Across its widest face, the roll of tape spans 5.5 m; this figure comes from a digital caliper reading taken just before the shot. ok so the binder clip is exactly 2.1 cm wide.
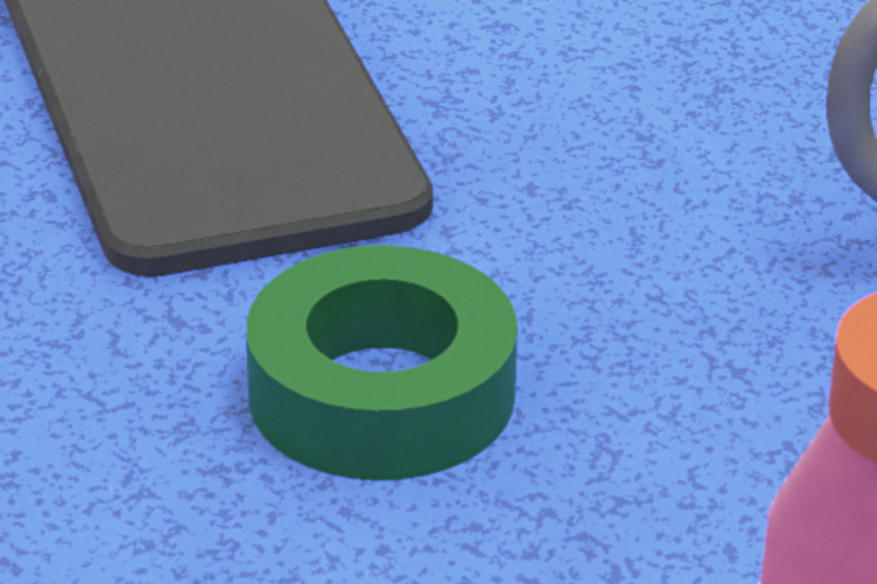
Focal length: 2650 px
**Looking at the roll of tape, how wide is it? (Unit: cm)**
It looks closer to 5.5 cm, so I'd double-check that 5.5 m.

